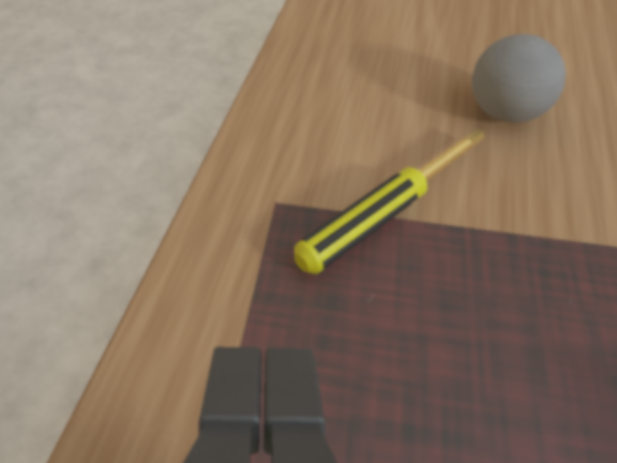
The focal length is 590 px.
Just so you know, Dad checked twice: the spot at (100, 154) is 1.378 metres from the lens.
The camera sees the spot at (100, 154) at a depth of 1.378 metres.
